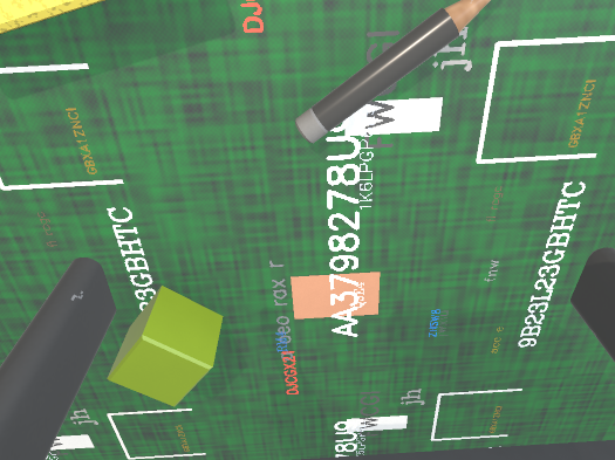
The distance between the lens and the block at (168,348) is 18.9 centimetres.
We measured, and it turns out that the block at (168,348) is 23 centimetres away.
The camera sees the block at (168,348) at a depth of 23 centimetres.
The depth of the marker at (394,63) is 18.1 centimetres.
